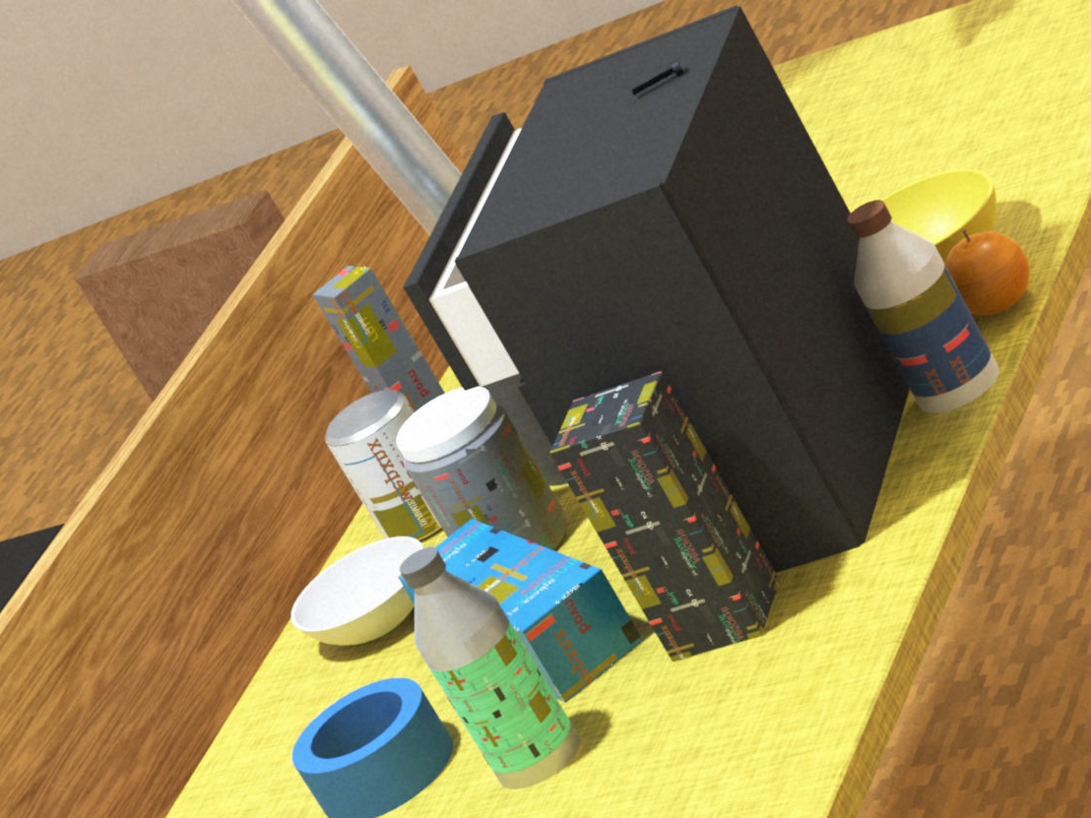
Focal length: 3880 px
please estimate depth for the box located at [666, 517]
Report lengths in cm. 270 centimetres
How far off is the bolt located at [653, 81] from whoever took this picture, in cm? 281 centimetres
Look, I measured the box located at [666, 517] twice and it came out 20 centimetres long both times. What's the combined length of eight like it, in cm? 160 centimetres
